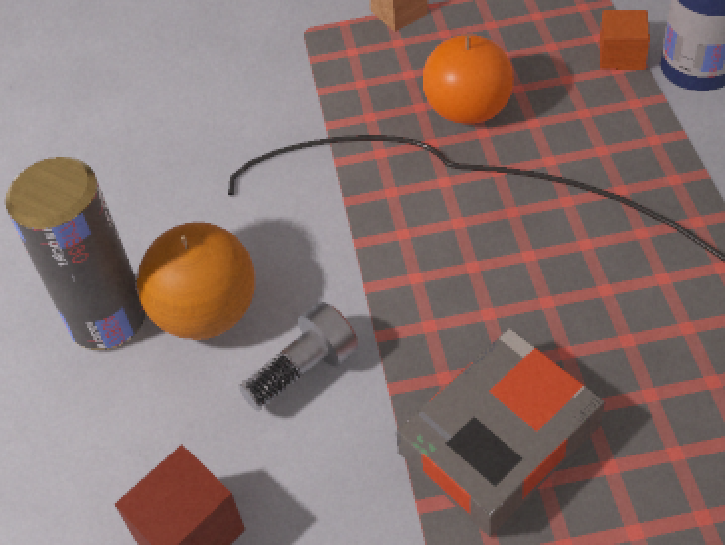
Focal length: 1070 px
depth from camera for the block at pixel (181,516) Roughly 558 millimetres.
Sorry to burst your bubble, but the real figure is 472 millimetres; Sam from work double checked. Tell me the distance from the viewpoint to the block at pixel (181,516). Based on your figure, 472 millimetres.
